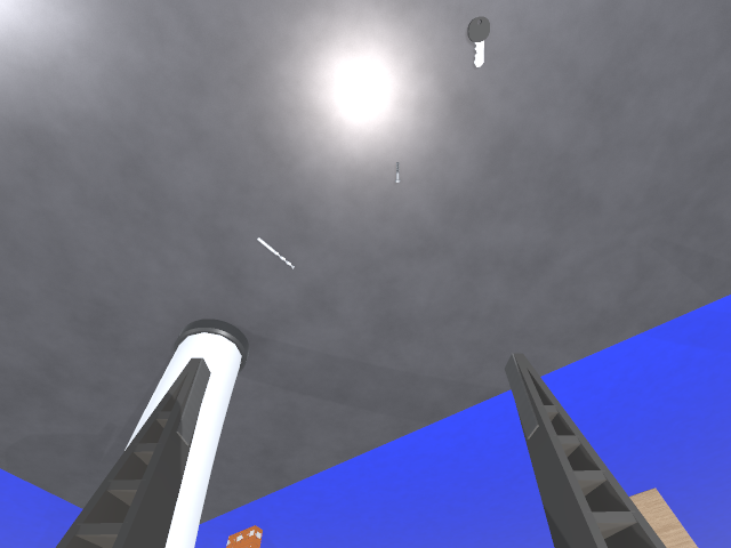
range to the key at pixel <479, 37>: 13.1 in
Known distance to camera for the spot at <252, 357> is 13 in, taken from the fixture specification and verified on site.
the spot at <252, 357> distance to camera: 13 in
